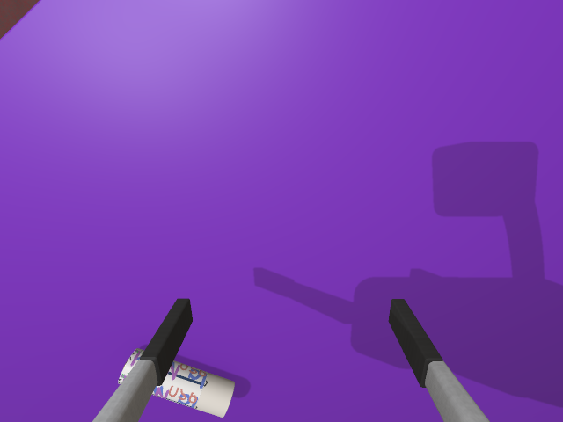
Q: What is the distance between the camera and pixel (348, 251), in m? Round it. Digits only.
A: 0.16
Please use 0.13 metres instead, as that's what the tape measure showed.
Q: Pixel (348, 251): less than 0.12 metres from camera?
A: no
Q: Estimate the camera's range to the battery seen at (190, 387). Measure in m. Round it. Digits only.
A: 0.14
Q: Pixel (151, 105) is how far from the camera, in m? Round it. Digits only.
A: 0.11
